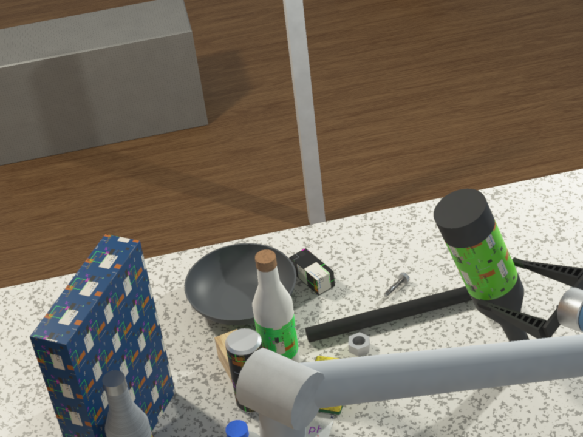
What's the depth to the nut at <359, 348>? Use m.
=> 1.9 m.
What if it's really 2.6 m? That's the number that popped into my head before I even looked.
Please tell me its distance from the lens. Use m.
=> 1.9 m.
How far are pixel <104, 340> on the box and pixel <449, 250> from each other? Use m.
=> 0.5 m.
